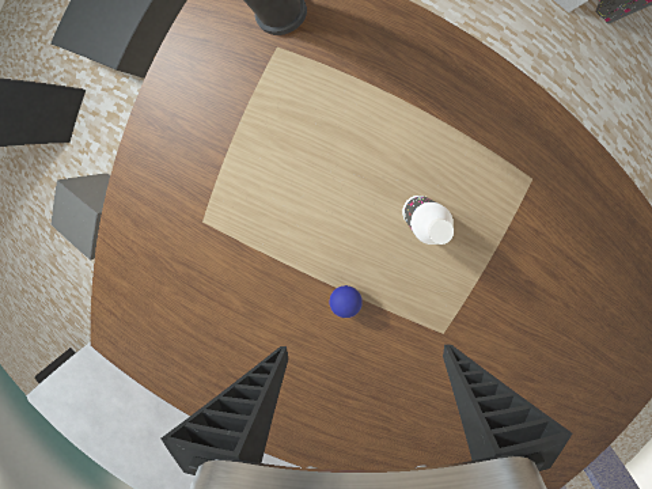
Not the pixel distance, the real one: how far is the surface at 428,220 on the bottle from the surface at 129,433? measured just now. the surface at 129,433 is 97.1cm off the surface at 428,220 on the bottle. 97.1cm
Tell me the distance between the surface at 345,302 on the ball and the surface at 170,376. 62.7cm
